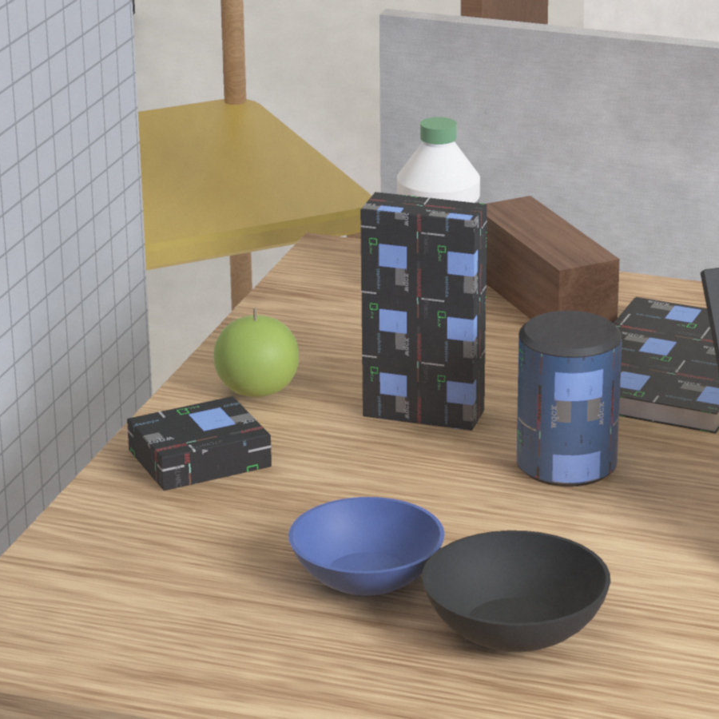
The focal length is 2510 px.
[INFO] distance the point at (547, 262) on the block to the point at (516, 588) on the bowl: 0.43 meters
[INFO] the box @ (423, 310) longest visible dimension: 0.18 meters
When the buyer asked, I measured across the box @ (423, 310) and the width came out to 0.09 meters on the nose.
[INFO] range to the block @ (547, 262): 1.99 meters
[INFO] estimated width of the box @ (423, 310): 0.09 meters
